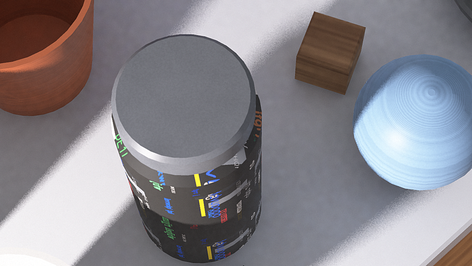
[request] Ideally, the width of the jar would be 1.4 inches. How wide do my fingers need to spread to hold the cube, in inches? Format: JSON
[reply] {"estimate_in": 1.2}
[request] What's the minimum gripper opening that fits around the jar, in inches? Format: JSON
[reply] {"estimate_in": 2.3}
